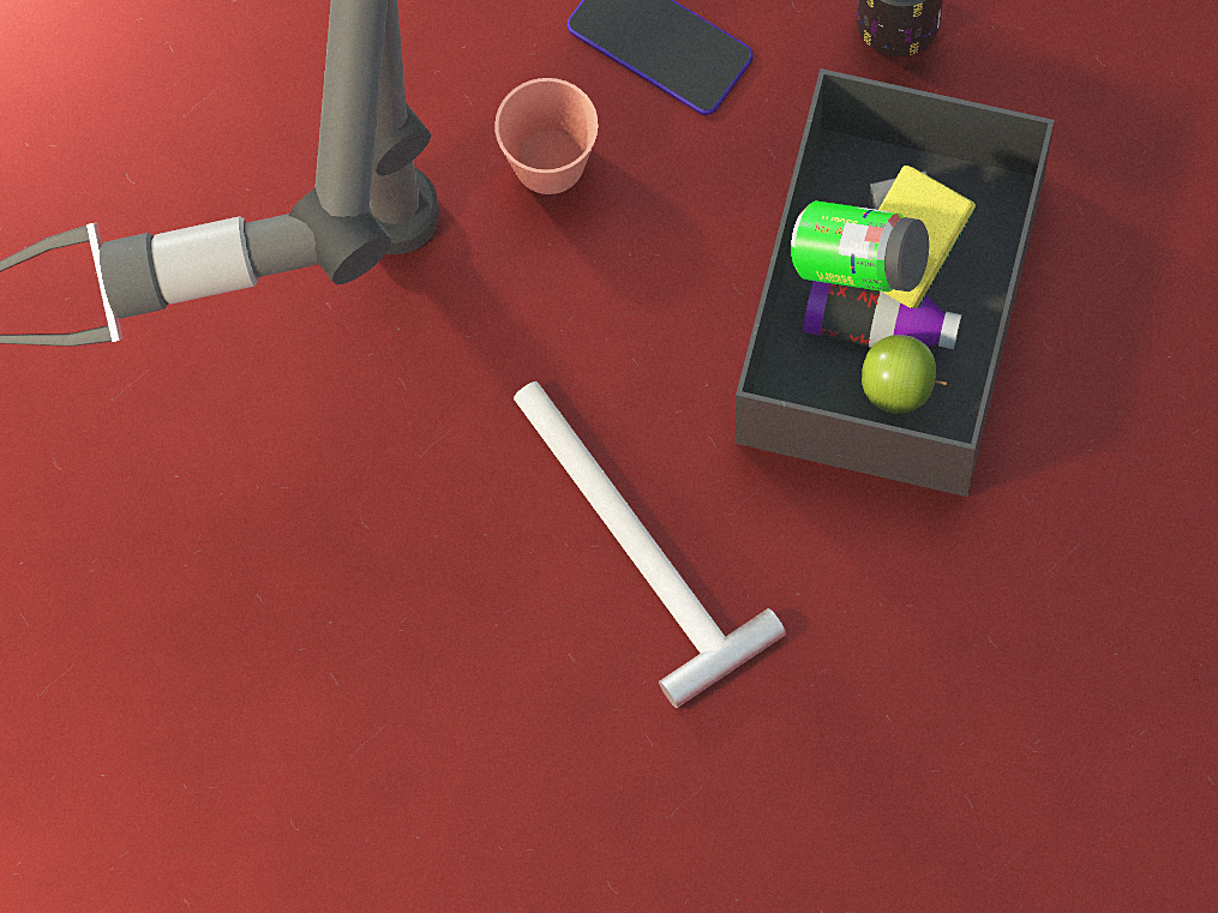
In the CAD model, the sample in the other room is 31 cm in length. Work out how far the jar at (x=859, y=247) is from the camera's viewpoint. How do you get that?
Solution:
Physical size ≈ 11.3 cm
Endpoints: (792, 237), (928, 257)
Apparent size = √((928 - 792)² + (257 - 237)²) = 137 px
Focal length ≈ 4930 px
Distance from the camera = focal length × physical size / apparent size = 4930 × 11.3 / 137 = 406.6 cm
